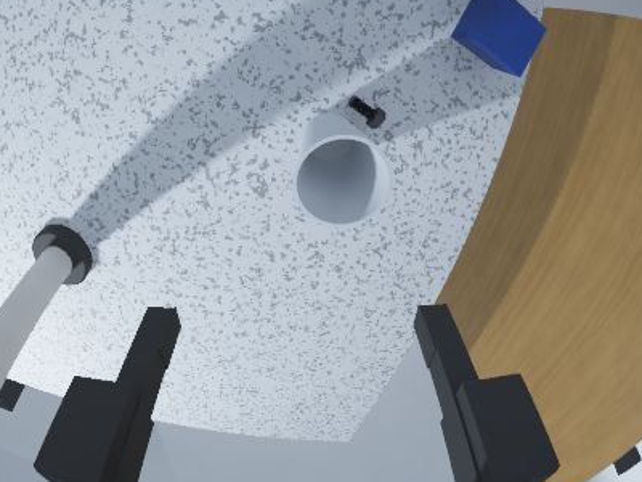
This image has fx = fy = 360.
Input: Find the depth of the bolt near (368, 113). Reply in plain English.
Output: About 32.5 cm from the camera.
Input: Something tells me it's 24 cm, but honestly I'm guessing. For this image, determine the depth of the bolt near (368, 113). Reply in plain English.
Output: Roughly 32.5 cm.
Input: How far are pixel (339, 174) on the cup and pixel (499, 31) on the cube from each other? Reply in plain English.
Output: It comes to 20 cm.
